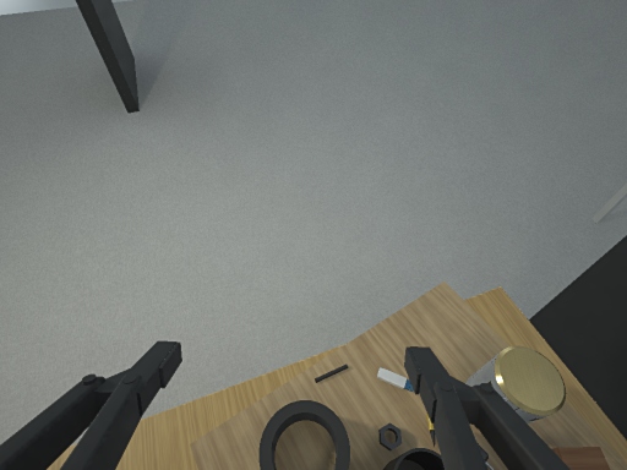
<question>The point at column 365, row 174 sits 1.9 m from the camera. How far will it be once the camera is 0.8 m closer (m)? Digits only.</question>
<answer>1.1</answer>
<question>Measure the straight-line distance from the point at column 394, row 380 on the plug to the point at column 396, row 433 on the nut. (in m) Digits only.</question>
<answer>0.067</answer>
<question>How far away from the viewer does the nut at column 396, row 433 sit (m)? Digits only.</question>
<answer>0.441</answer>
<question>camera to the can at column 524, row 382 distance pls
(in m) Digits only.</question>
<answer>0.382</answer>
